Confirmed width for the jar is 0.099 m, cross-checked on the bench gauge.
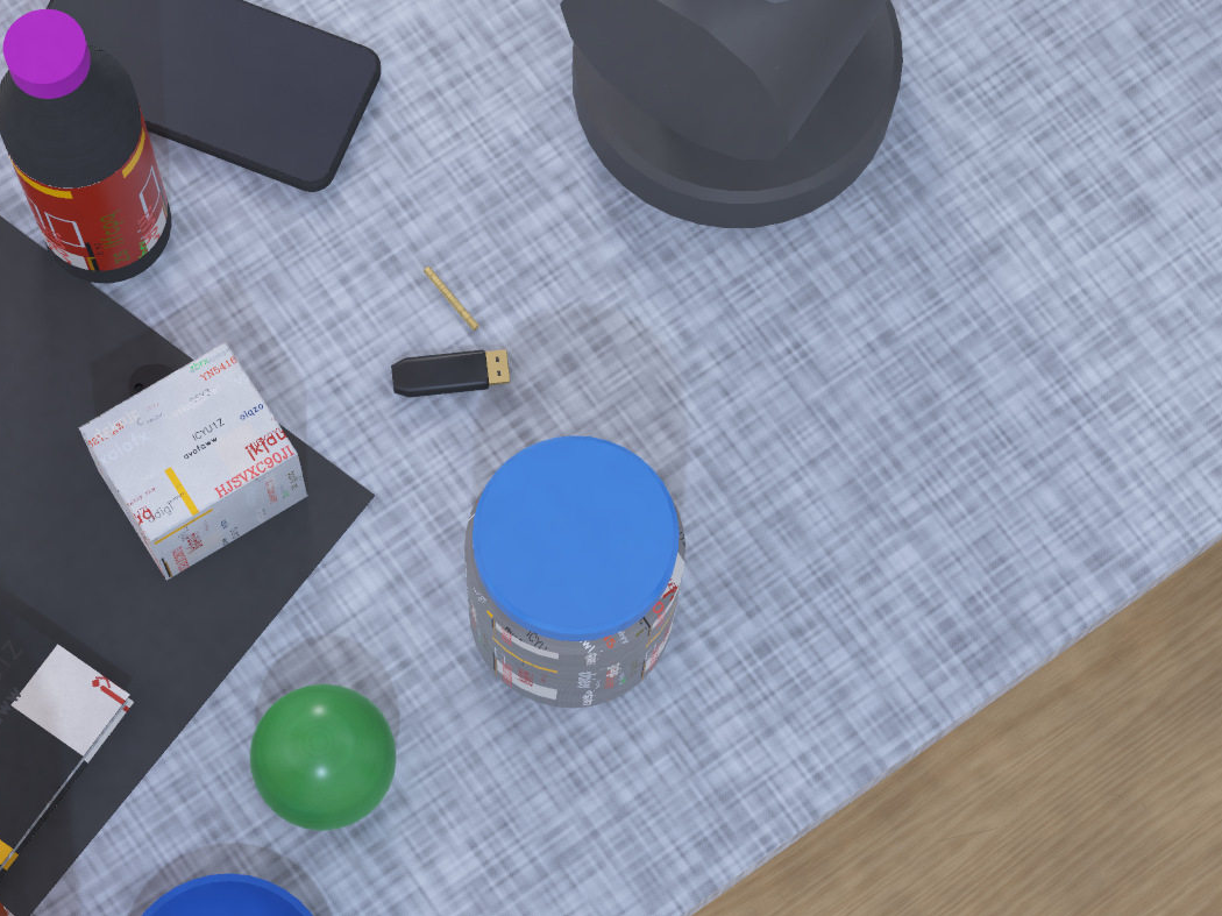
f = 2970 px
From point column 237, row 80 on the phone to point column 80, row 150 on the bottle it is 0.188 m.
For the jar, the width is 0.099 m.
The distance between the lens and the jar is 1.325 m.
